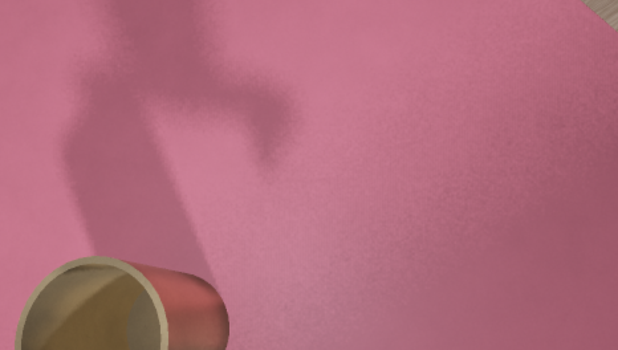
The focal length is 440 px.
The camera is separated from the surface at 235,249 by 263mm.
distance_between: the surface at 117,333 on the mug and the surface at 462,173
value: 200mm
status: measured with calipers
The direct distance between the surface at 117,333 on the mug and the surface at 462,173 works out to 200mm.
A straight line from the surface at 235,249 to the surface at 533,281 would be 149mm long.
